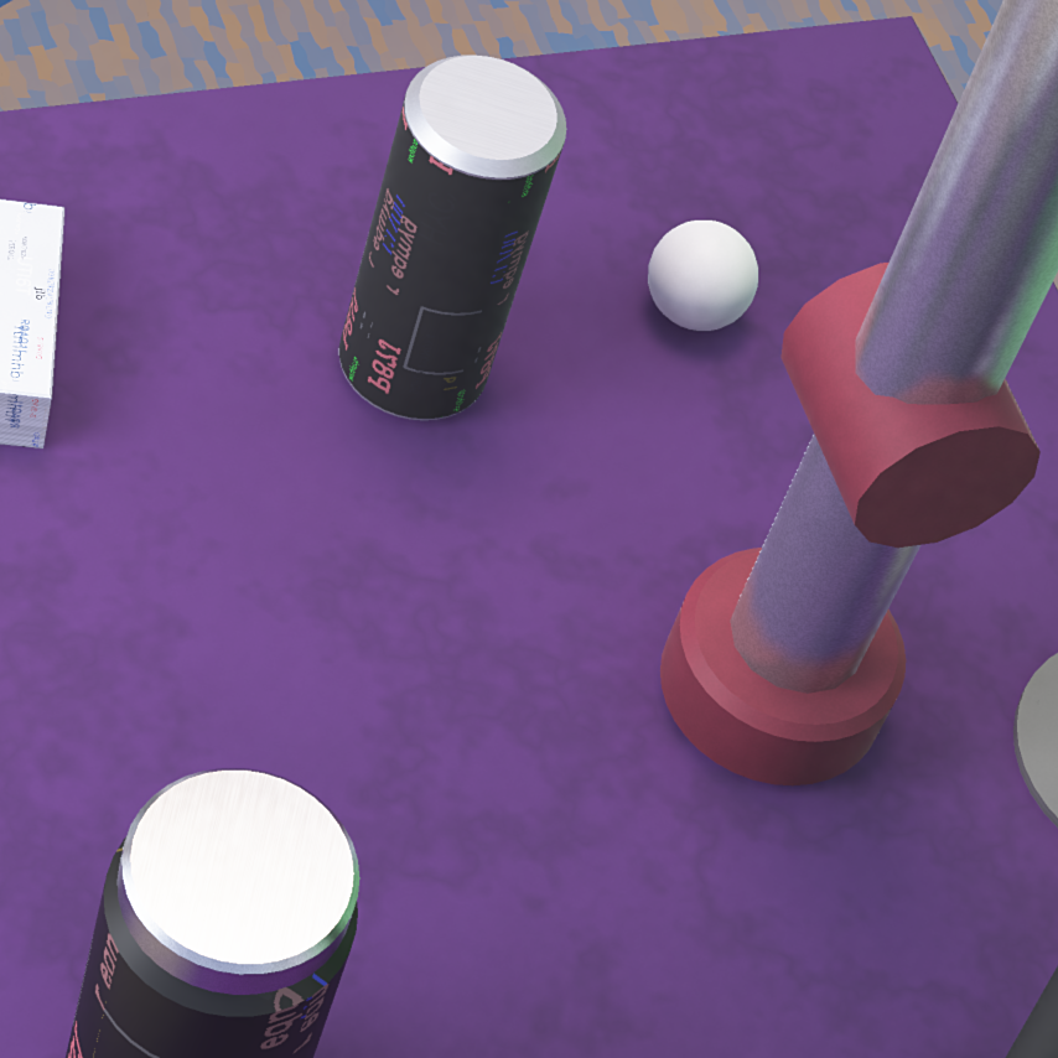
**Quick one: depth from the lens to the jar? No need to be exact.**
88 centimetres

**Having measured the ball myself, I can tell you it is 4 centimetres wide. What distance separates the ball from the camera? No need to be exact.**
124 centimetres

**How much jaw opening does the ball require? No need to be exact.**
4 centimetres

